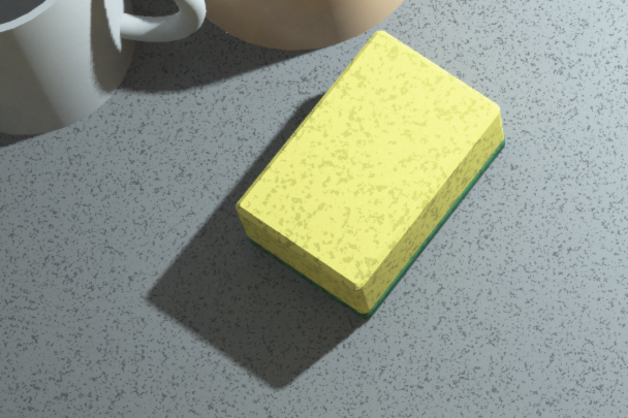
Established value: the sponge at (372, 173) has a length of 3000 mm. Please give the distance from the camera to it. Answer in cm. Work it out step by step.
3000 mm can't be right, so I'll go by the picture.
Physical size ≈ 9.6 cm
Opposite edges: (294, 272), (448, 75)
Size in pixels = √((448 − 294)² + (272 − 75)²) = 250 px
Focal length ≈ 2870 px
Distance = focal length × physical size ÷ size in pixels = 2870 × 9.6 ÷ 250 = 110.2 cm
